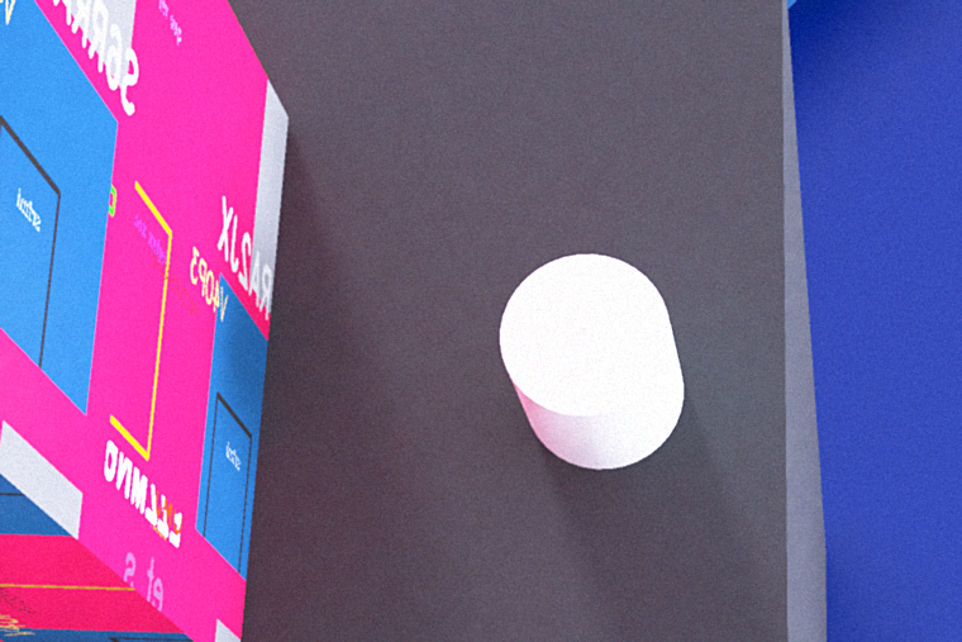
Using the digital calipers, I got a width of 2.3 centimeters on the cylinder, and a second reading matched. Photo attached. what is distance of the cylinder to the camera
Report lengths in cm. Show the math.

Actual span ~ 2.3 cm (your figure)
Edge pixels: (518, 392), (670, 331)
Span in pixels = sqrt((670 - 518)**2 + (392 - 331)**2) = 164 px
Focal length ~ 2650 px
Depth = focal length * actual span / span in pixels = 2650 * 2.3 / 164 = 37.2 cm
